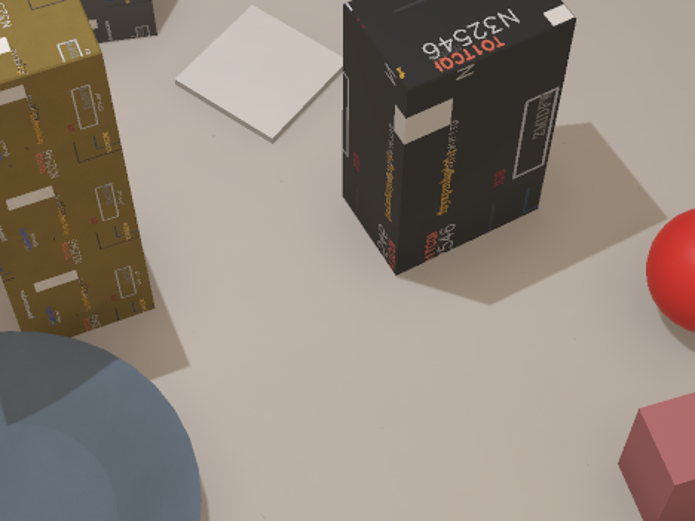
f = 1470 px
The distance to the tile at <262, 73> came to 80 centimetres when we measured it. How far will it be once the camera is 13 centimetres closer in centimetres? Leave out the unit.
67

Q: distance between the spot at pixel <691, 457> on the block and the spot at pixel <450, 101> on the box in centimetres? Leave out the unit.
18.4

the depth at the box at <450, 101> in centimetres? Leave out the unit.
63.5

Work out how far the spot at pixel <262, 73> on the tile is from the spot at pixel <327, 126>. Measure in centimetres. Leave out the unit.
4.9

